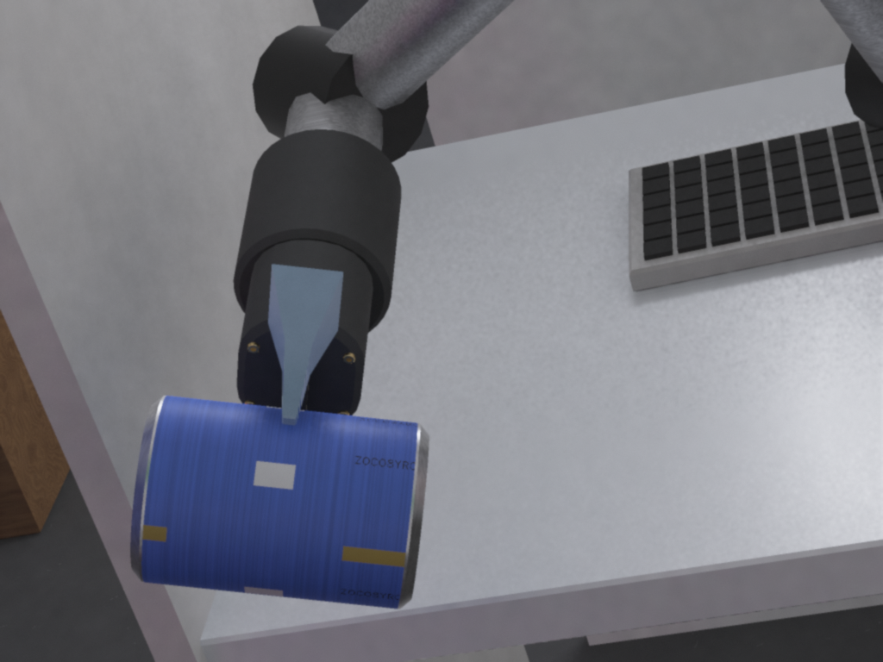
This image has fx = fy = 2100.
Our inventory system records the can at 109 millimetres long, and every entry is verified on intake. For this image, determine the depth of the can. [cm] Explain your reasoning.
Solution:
Real span ~ 10.9 cm (your figure)
Opposite edges: (135, 486), (422, 517)
Span in pixels = sqrt((422 - 135)**2 + (517 - 486)**2) = 289 px
Depth = focal length * real span / span in pixels = 2100 * 10.9 / 289 = 79.2 cm
